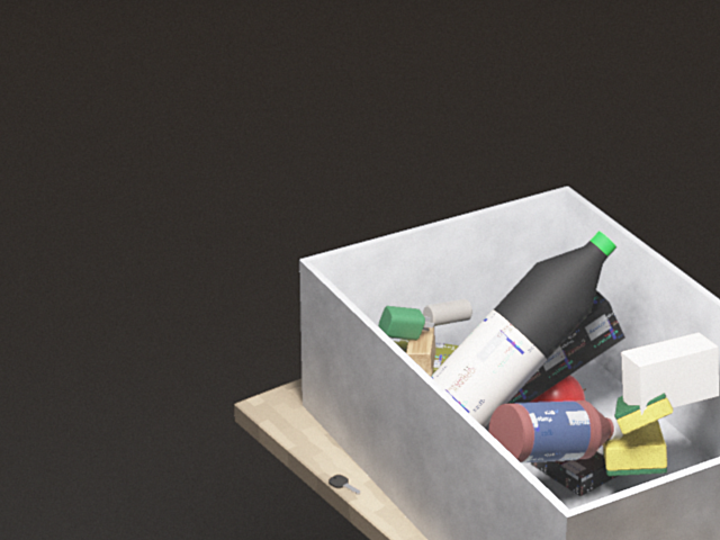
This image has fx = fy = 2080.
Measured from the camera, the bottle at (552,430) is 240 cm away.
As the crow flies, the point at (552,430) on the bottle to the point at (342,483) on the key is 29 cm.
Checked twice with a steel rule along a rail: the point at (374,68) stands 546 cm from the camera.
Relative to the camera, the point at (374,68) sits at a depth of 546 cm.
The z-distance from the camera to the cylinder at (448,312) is 259 cm.
